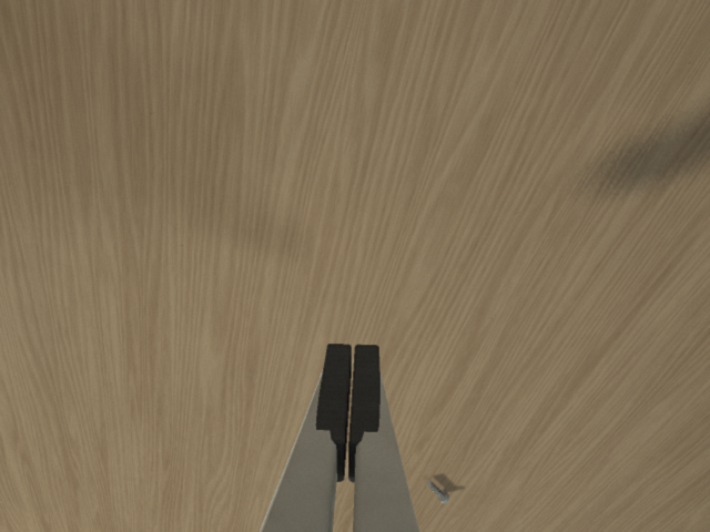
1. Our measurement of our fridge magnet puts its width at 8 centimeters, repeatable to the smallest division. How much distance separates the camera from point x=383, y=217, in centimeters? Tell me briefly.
Roughly 15.6 cm from the viewpoint.
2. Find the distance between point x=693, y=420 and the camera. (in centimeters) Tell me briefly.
Its depth is about 21.3 cm.
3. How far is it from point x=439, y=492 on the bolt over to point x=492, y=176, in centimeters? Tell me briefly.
21.8 cm or so.
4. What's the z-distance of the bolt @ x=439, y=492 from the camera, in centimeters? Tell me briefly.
The depth is 24.4 cm.
